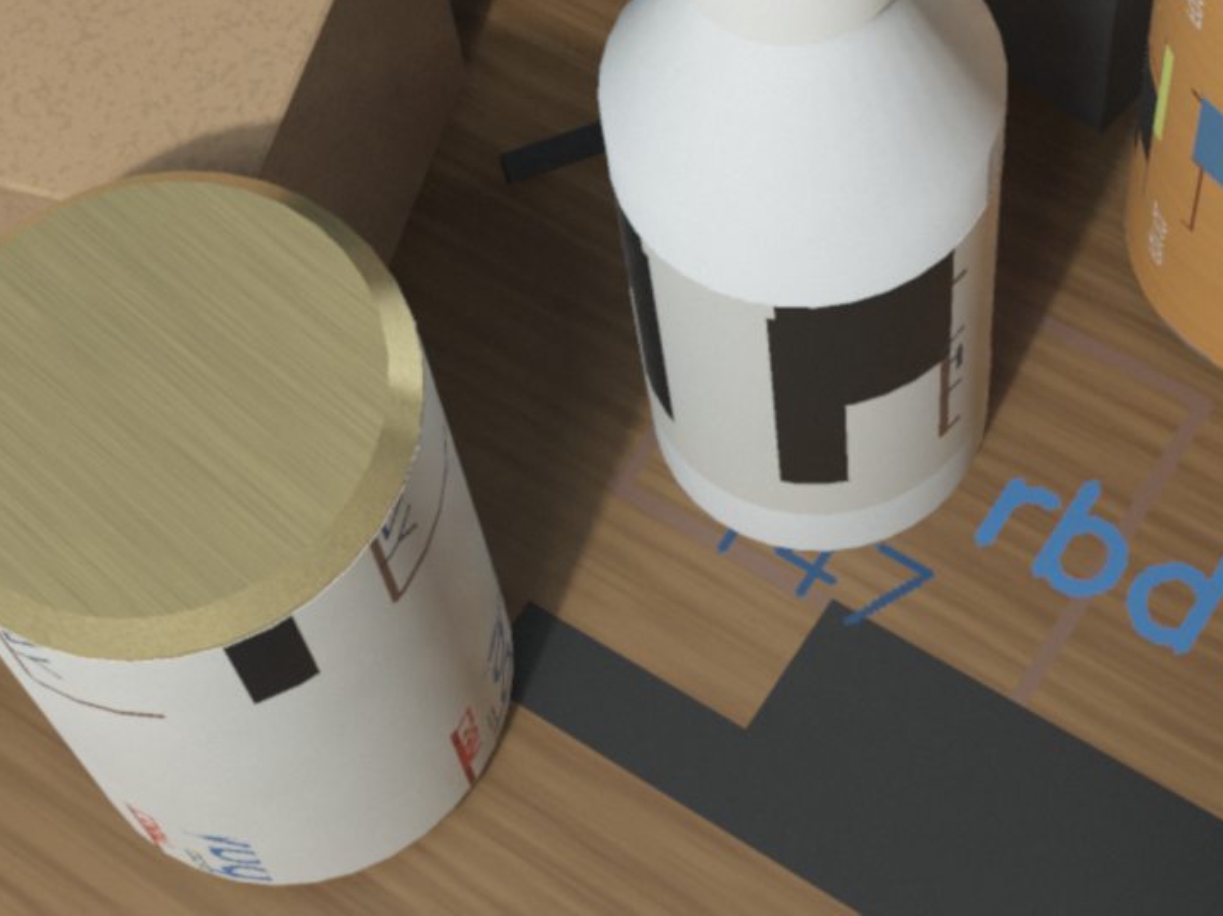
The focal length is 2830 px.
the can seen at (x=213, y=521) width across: 7.1 centimeters
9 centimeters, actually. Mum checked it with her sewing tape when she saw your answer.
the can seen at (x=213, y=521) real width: 9 centimeters
